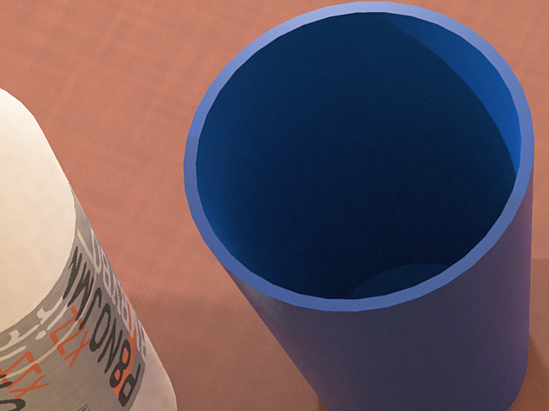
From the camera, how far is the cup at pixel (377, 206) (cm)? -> I'd estimate 72 cm.
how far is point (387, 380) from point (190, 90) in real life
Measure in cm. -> The distance is about 15.5 cm.
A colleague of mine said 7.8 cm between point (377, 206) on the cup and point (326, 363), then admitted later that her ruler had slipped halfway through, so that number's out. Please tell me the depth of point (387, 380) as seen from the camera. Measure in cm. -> About 66.3 cm.
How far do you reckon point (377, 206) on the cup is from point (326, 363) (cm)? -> Just about 7.3 cm.
